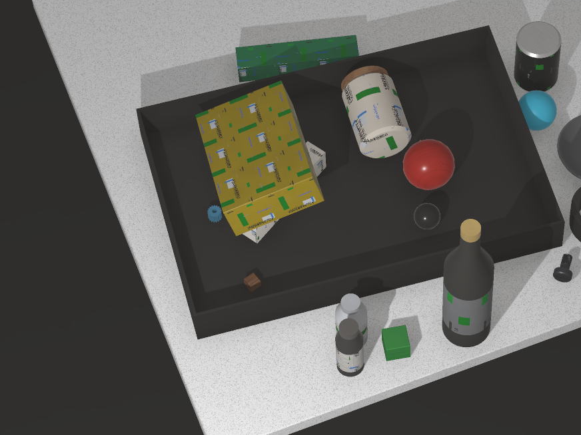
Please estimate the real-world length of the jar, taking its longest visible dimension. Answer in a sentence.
The longest visible dimension of the jar is 0.15 metres.
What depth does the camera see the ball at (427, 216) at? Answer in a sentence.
The z-distance from the camera to the ball at (427, 216) is 3.63 metres.
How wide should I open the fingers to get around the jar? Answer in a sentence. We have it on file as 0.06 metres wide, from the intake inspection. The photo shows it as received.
For the jar, the width is 0.06 metres.
